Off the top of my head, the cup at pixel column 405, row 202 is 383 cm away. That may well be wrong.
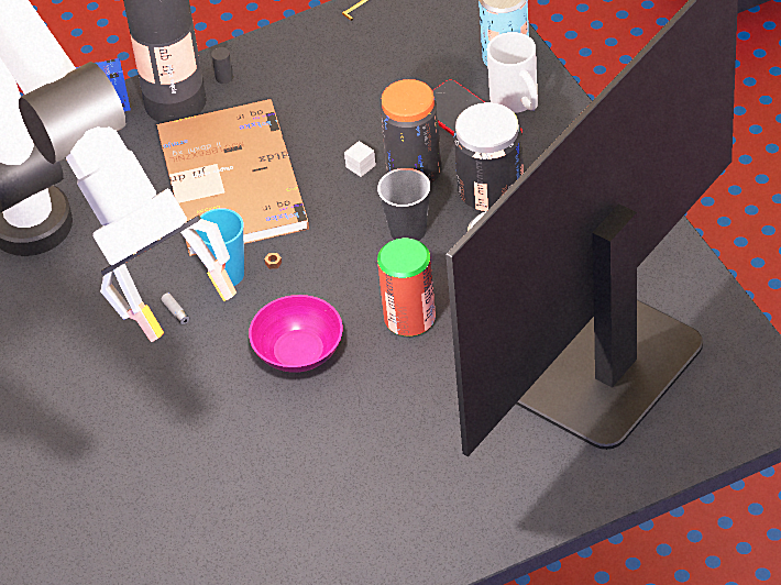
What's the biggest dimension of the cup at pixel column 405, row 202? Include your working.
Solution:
Distance from the camera: about 329.3 cm
Edges: (403, 168), (403, 238)
Apparent span = 238 - 168 = 70 px
Focal length: about 2510 px
True span = distance from the camera * apparent span / focal length = 329.3 * 70 / 2510 = 9.2 cm
